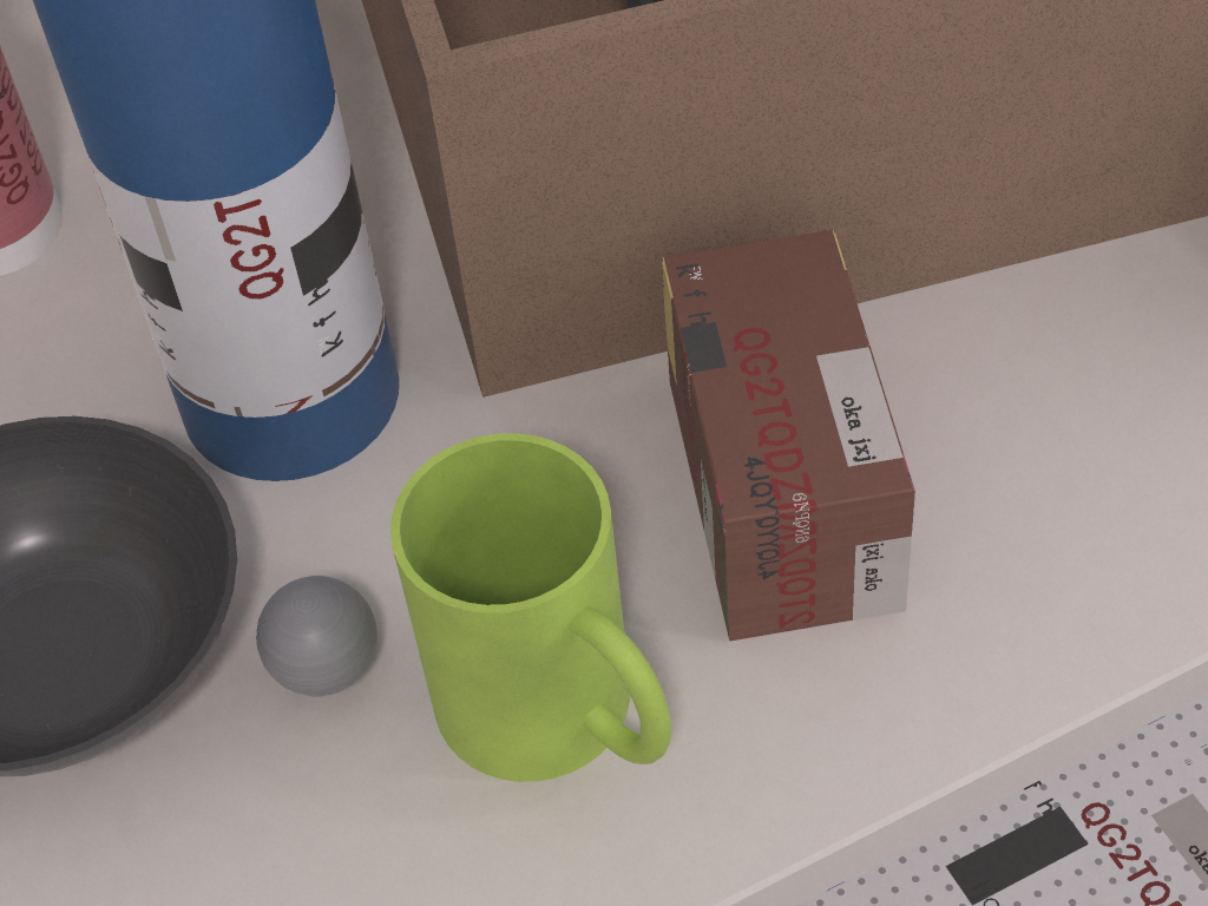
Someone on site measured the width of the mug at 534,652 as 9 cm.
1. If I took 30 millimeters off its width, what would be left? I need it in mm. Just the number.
60
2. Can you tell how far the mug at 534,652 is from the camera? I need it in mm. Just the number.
912
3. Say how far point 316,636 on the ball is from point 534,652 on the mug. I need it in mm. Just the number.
130
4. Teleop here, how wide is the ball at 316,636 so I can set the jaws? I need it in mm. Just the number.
56
